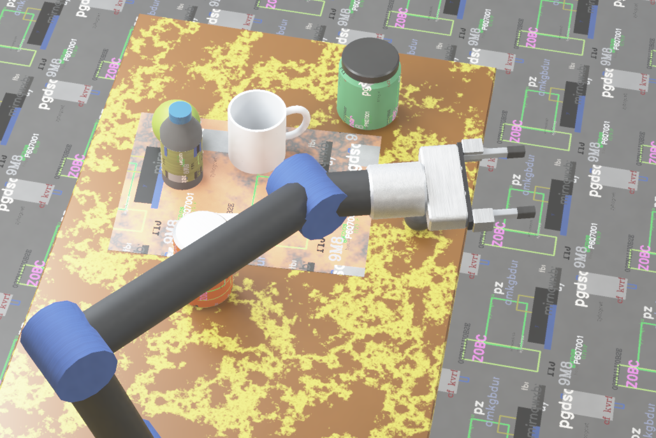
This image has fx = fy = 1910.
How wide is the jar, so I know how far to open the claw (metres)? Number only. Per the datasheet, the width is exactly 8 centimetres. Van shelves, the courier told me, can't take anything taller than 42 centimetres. 0.08
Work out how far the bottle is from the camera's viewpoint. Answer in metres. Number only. 2.41
